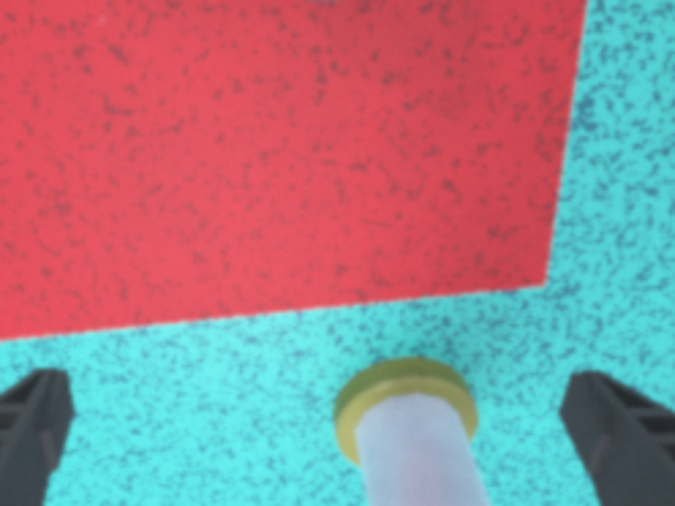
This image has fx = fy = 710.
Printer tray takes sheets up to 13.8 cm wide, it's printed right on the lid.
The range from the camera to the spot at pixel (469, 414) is 45.1 cm.
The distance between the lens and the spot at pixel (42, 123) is 33.4 cm.
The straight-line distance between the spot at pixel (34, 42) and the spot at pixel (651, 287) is 36 cm.
